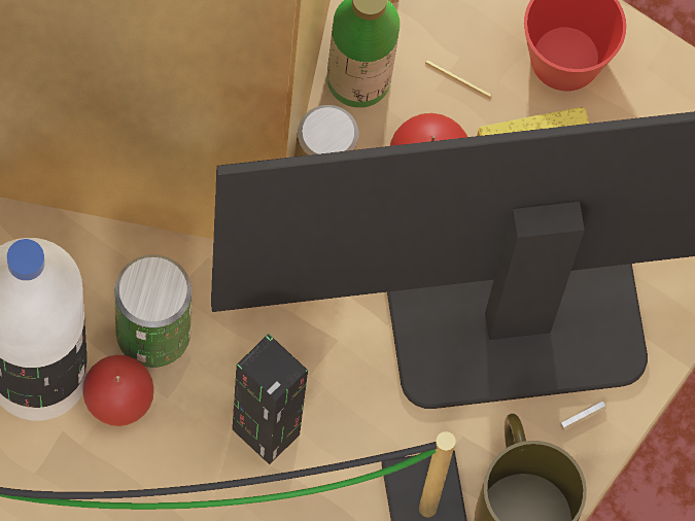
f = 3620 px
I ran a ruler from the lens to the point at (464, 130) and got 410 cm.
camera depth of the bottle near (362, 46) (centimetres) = 395
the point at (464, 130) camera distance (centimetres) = 410
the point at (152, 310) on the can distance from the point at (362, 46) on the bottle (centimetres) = 38
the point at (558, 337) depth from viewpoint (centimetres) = 401
